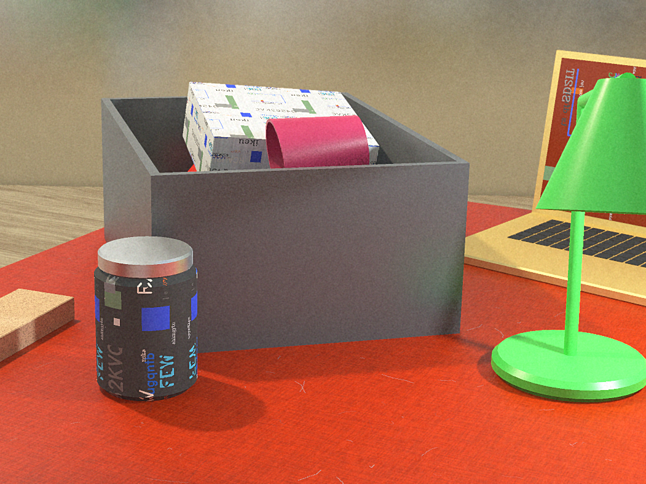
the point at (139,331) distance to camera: 1045 mm.
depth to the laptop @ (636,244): 1519 mm.
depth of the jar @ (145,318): 1042 mm.
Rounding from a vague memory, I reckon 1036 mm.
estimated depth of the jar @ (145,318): 1042 mm.
